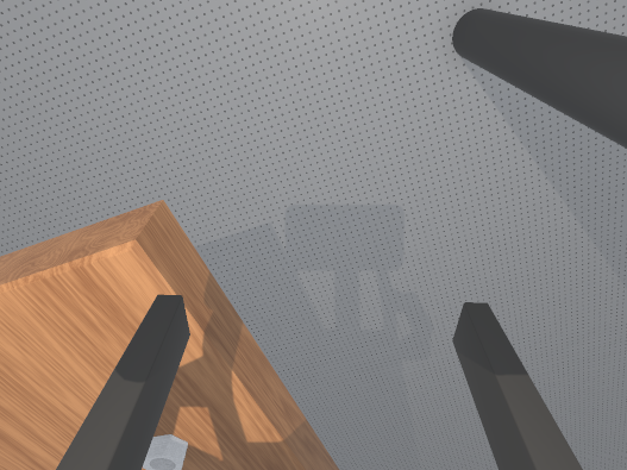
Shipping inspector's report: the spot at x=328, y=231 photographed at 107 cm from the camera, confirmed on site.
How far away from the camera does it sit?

107 cm

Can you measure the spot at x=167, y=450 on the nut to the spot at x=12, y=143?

~104 cm

